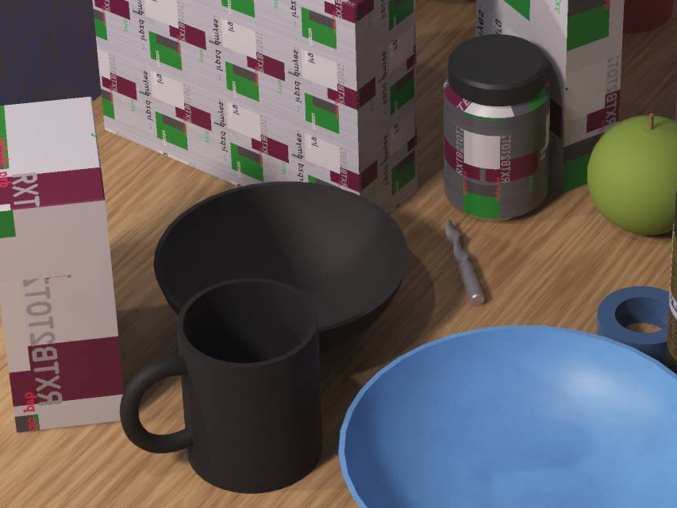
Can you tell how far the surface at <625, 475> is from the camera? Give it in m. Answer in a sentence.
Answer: I'd estimate 1.4 m.
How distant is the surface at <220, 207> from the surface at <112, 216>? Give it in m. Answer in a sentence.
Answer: The distance is about 0.1 m.
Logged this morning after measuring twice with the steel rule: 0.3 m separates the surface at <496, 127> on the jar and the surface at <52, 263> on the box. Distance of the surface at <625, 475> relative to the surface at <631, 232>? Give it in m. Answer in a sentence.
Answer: It comes to 0.2 m.
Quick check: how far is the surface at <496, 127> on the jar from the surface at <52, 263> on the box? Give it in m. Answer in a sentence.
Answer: It comes to 0.3 m.
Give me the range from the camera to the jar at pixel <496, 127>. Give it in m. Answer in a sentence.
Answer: The camera is 1.6 m from the jar at pixel <496, 127>.
